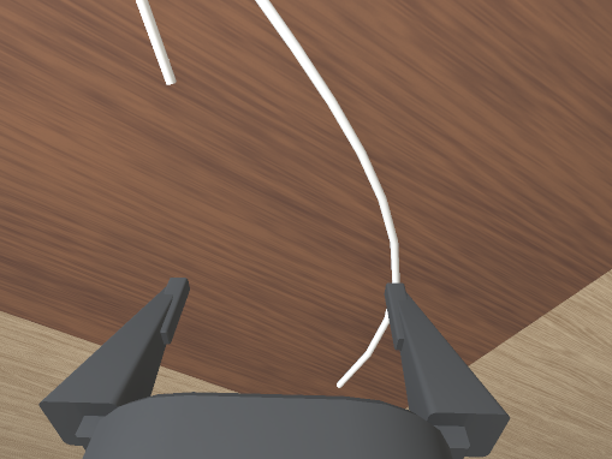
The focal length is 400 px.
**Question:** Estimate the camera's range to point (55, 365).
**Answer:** 148.6 cm

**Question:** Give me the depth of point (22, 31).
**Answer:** 19.3 cm

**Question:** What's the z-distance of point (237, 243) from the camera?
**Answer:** 26.7 cm

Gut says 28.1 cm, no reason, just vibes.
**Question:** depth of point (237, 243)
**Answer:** 26.7 cm

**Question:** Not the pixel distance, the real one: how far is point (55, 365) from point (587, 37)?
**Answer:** 177.2 cm

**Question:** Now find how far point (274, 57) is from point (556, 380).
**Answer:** 161.5 cm

